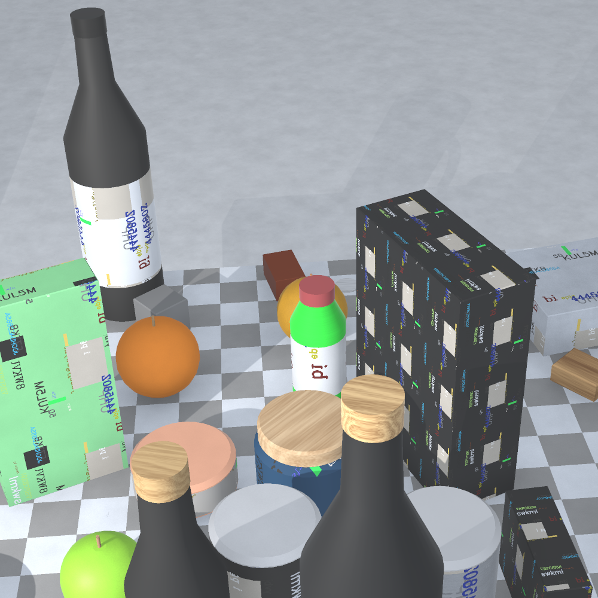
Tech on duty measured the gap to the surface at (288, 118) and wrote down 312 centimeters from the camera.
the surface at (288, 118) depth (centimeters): 312
